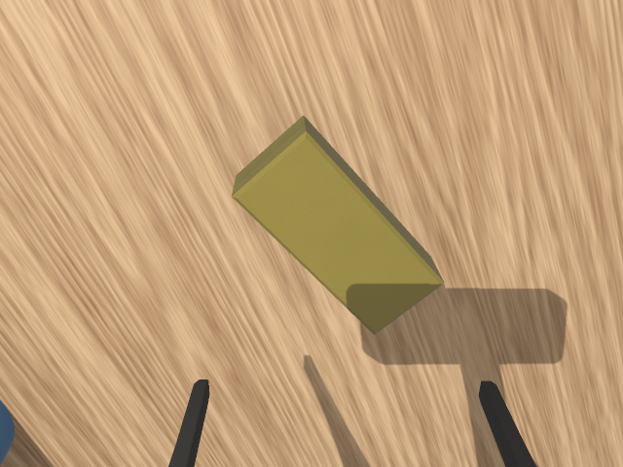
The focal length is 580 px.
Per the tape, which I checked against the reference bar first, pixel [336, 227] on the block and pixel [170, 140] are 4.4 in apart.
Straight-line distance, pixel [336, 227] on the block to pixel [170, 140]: 4.4 in.
